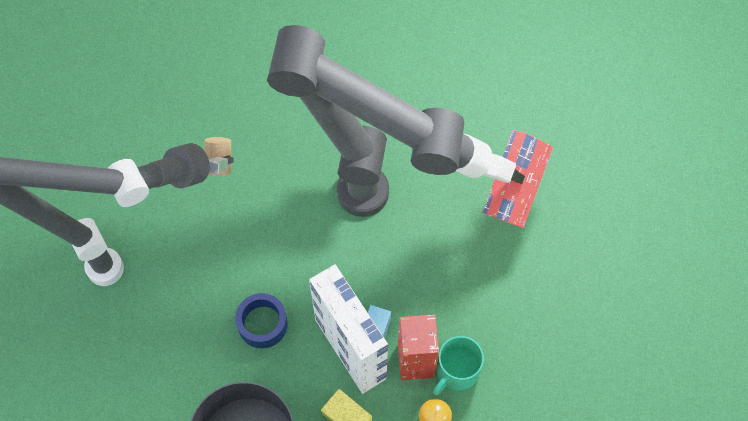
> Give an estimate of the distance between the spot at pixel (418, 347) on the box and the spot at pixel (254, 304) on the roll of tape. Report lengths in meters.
0.39
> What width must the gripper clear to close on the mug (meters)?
0.09
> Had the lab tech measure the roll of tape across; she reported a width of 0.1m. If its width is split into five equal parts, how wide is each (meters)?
0.02
